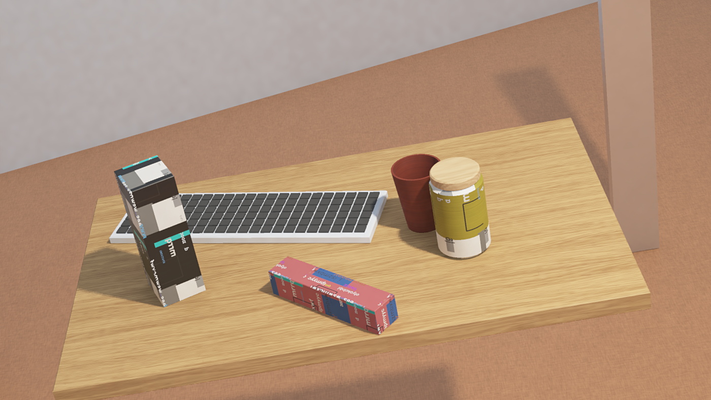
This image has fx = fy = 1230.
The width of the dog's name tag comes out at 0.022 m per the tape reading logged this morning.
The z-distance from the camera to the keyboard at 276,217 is 1.9 m.
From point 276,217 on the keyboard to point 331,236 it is 0.1 m.
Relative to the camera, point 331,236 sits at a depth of 1.9 m.
